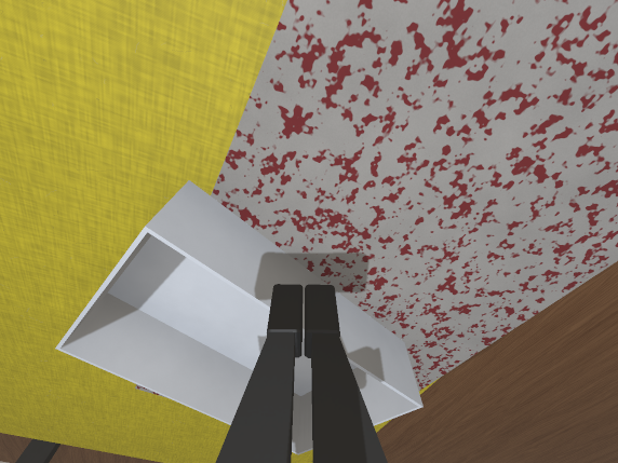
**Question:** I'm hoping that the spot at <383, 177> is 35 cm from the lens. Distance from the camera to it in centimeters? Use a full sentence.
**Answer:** Seen from the camera, the spot at <383, 177> lies at a depth of 18cm.

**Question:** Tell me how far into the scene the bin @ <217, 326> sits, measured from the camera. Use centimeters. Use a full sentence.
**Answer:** The bin @ <217, 326> is at a depth of 25.7cm.

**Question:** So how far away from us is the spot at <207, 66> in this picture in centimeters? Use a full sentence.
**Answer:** The range from the camera to the spot at <207, 66> is 15.1cm.

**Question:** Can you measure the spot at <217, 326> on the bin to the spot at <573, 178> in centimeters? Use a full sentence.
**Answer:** The distance from the spot at <217, 326> on the bin to the spot at <573, 178> is 28.2cm.

